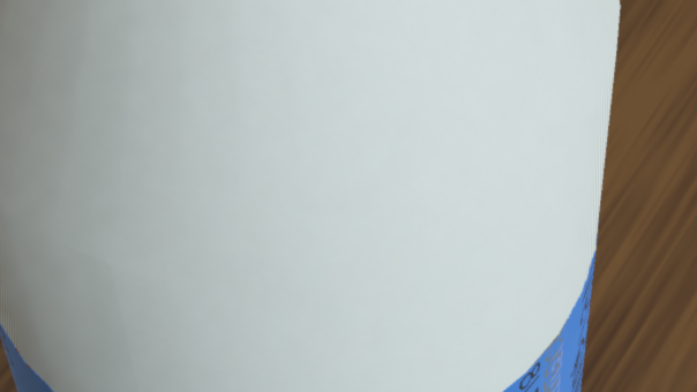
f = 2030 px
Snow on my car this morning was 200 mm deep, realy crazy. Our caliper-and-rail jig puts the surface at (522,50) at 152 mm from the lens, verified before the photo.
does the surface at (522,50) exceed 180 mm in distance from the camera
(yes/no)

no

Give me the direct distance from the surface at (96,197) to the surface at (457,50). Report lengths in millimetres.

about 29 mm

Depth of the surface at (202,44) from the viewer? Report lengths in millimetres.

about 142 mm

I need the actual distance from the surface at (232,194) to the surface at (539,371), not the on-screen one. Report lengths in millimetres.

about 45 mm

